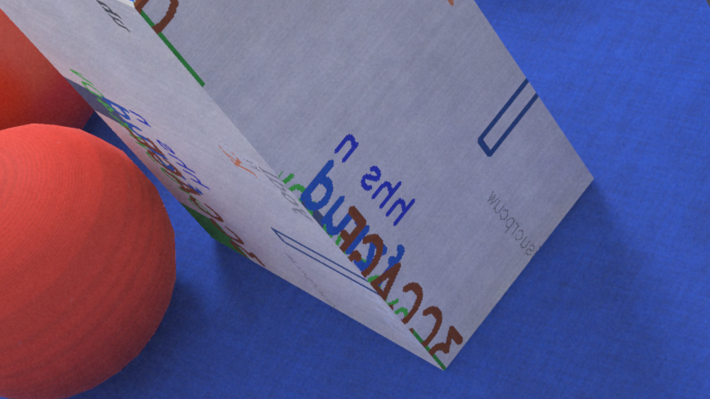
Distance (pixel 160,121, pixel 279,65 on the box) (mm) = 59
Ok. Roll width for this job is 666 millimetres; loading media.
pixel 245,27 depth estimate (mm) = 448
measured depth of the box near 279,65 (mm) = 458
